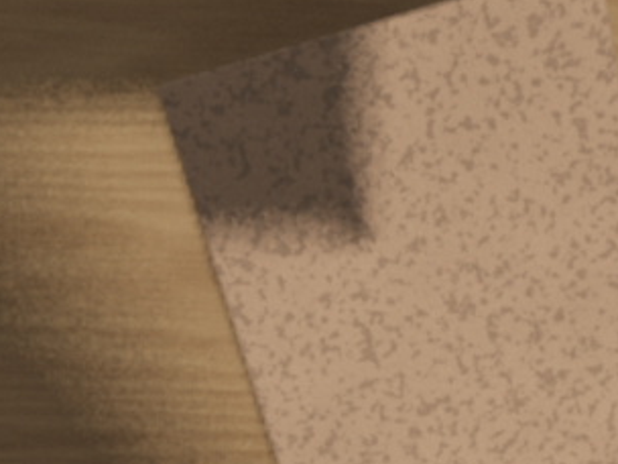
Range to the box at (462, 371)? Around 6.9 in
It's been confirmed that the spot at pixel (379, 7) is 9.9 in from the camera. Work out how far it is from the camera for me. 9.9 in
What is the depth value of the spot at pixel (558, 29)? Around 6.5 in
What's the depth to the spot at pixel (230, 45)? Around 9.9 in
